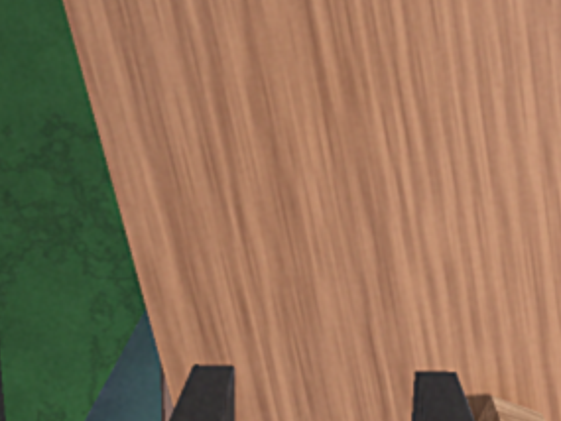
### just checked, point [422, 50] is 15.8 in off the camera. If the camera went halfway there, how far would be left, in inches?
7.9 in

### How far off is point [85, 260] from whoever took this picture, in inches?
53.4 in

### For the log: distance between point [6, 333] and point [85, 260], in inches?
7.9 in

